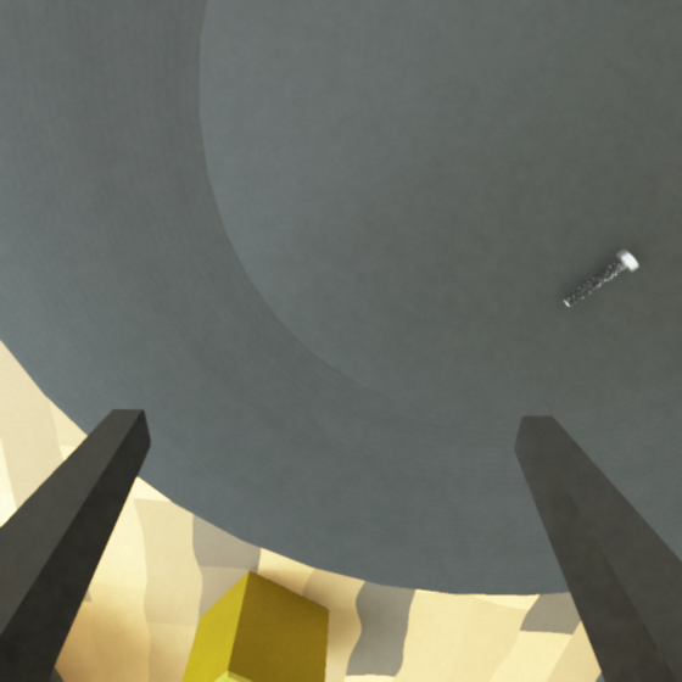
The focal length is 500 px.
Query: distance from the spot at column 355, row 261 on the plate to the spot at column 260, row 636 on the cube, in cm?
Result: 13.4
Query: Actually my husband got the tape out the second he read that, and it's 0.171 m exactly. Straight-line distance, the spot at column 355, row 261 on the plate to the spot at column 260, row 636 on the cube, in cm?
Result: 17.1
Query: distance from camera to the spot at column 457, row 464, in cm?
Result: 19
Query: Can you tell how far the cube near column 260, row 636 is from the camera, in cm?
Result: 21.8
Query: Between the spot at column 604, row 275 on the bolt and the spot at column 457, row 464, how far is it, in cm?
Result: 8.5
